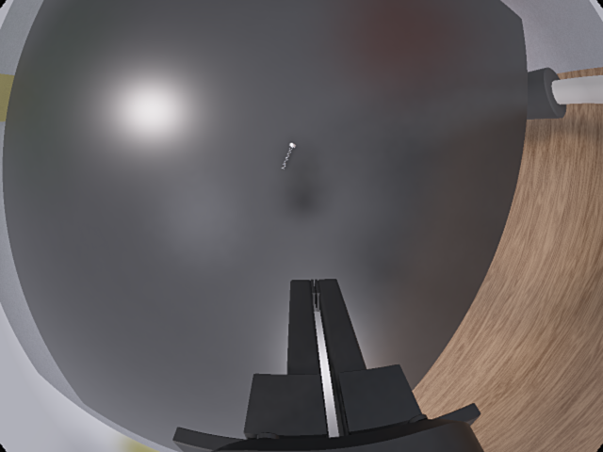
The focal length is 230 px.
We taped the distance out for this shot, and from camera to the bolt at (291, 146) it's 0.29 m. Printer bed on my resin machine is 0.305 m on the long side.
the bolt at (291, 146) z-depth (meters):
0.29
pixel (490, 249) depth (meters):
0.346
